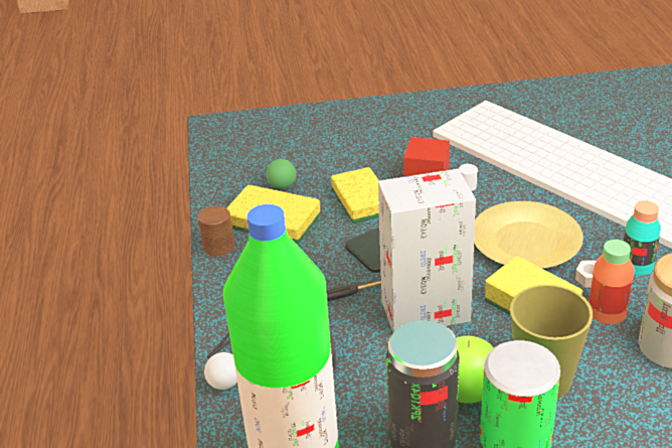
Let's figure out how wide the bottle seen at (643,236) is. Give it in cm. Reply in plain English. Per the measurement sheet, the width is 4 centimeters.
The bottle seen at (643,236) measures 4 centimeters across.
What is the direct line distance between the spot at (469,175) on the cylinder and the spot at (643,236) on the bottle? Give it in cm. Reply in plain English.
The straight-line distance between the spot at (469,175) on the cylinder and the spot at (643,236) on the bottle is 27.9 centimeters.
